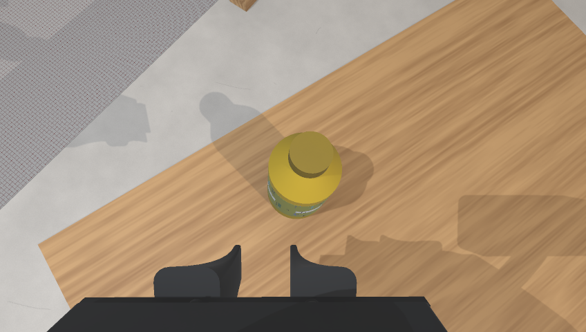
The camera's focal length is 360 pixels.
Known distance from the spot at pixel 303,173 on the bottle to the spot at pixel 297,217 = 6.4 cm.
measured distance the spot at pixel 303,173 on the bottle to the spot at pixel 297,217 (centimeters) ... 6.4
